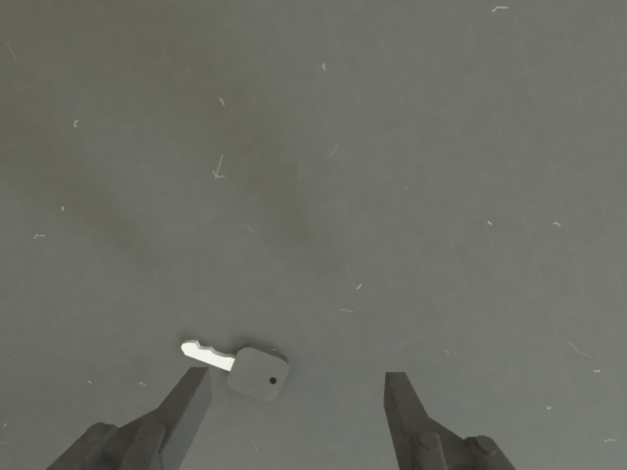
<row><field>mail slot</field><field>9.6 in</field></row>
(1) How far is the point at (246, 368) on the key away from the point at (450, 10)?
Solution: 6.8 in
